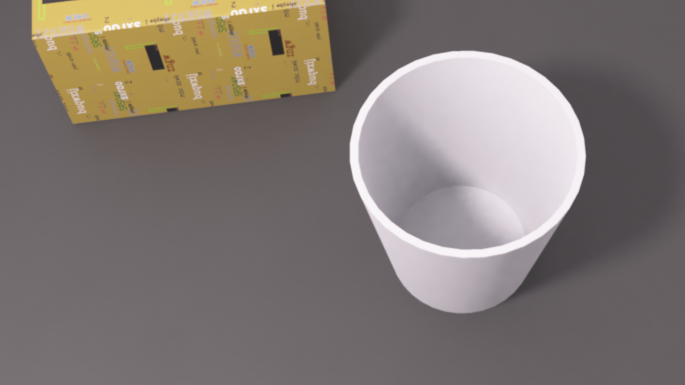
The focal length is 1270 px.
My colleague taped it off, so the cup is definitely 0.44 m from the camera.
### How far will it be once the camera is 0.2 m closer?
That comes to 0.24 m.

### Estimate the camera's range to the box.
Depth: 0.417 m.

